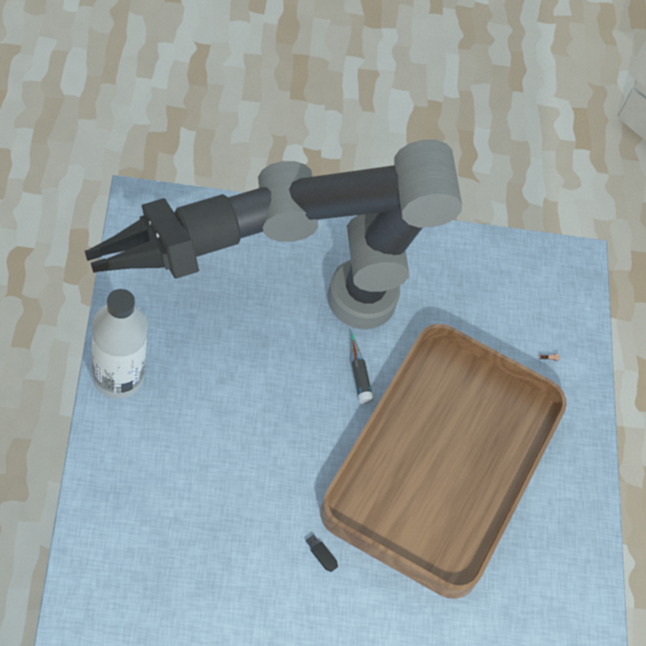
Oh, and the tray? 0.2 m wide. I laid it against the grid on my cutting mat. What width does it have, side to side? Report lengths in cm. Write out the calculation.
Actual size = 20.0 cm (from the question)
Answer: 20.0 cm
